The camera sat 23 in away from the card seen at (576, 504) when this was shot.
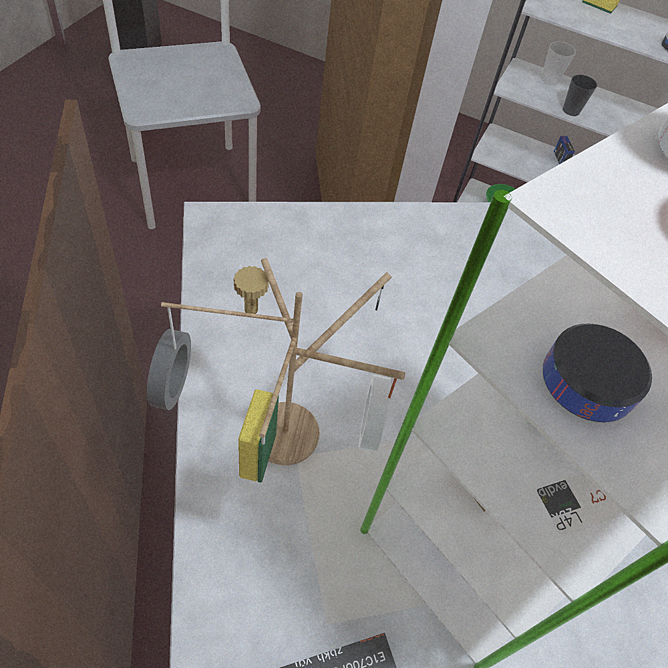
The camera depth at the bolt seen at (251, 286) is 29 in.
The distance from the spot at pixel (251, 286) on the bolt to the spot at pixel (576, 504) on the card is 16 in.
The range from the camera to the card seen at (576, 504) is 23 in.
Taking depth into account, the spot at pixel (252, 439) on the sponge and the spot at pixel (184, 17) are 102 in apart.
